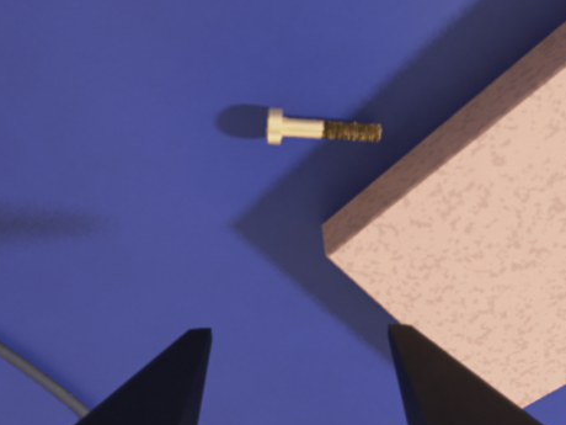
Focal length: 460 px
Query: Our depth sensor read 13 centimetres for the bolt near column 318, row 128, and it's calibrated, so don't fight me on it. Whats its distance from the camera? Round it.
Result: It's 13 centimetres away.
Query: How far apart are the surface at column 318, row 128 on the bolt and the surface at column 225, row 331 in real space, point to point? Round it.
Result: Straight line: 9 centimetres.
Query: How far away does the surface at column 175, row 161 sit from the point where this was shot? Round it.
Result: That's 14 centimetres.
